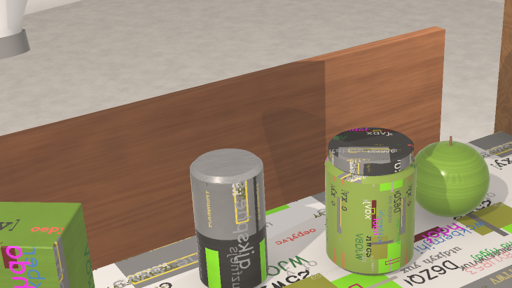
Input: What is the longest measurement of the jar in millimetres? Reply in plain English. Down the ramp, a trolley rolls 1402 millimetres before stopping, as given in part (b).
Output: My estimate is 139 millimetres.
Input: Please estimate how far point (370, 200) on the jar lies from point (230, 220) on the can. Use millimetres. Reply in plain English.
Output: Just about 128 millimetres.
